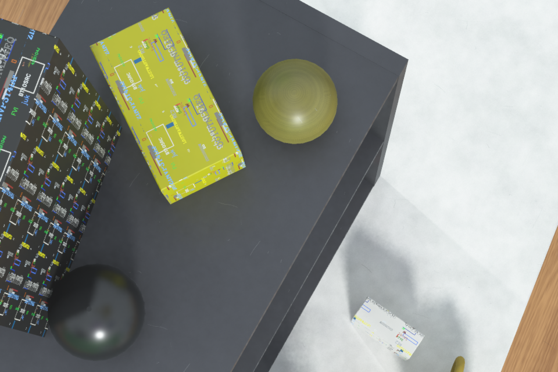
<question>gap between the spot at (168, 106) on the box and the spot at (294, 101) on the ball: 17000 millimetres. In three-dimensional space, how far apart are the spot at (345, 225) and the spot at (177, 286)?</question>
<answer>roughly 601 millimetres</answer>
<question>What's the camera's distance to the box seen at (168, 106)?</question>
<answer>roughly 1113 millimetres</answer>
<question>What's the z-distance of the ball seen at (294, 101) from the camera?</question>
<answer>roughly 1118 millimetres</answer>
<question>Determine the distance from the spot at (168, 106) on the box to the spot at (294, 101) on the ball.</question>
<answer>17000 millimetres can't be right. It looks like about 95 millimetres.</answer>
